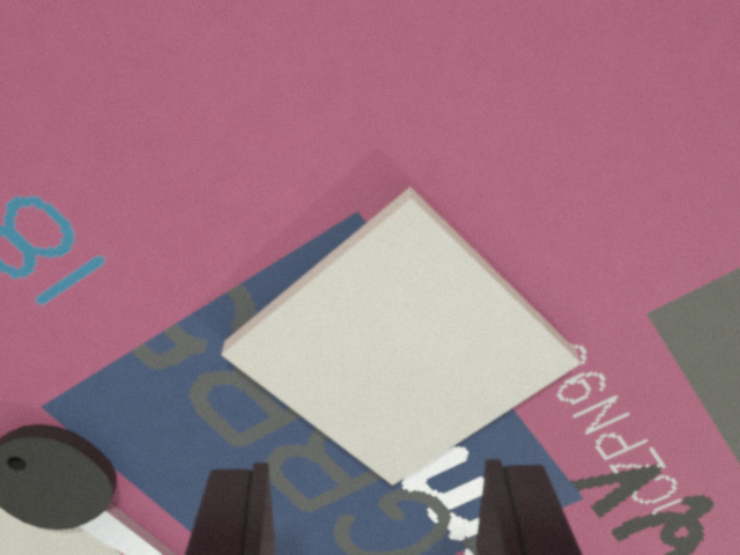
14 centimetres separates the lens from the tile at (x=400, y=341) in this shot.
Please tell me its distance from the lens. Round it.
14 centimetres.
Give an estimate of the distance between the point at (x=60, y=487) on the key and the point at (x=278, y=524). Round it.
5 centimetres.
